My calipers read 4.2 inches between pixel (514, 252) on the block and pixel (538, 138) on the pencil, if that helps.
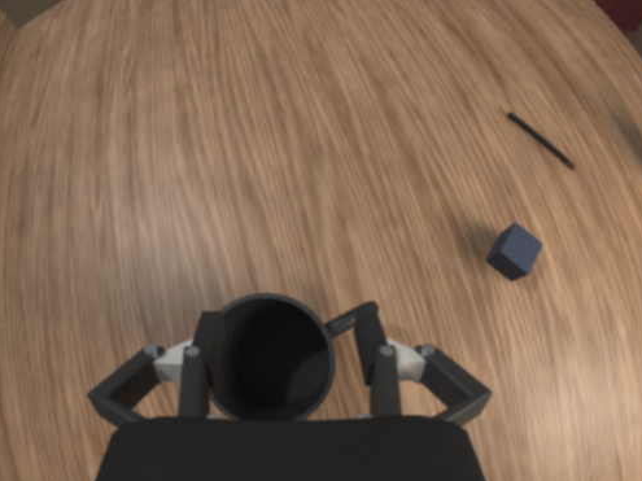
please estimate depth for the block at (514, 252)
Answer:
7 inches.
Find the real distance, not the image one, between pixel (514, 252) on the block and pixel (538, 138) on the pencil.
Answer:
4.2 inches.
